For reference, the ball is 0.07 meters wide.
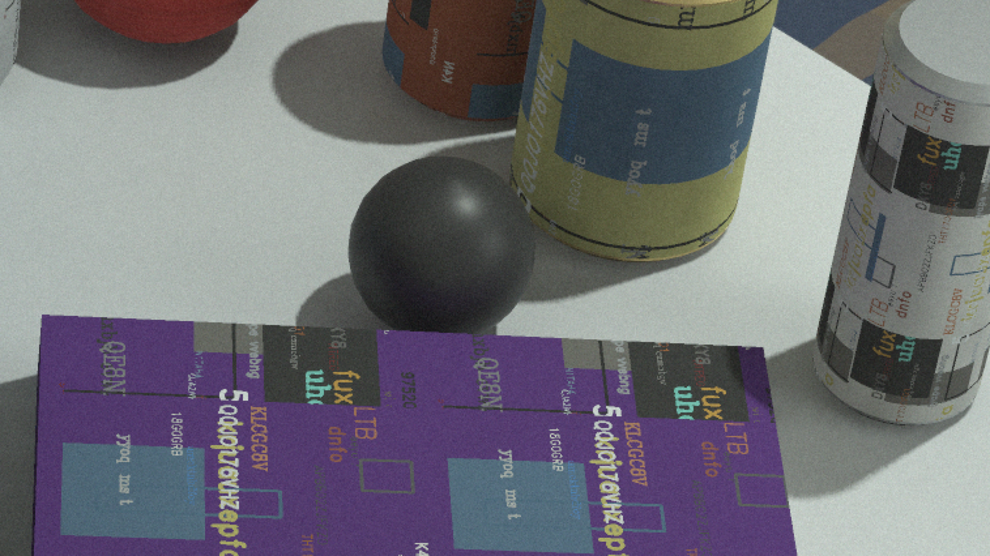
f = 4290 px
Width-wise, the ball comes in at 0.07 meters.
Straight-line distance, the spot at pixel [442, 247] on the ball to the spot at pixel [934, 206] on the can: 0.19 meters.
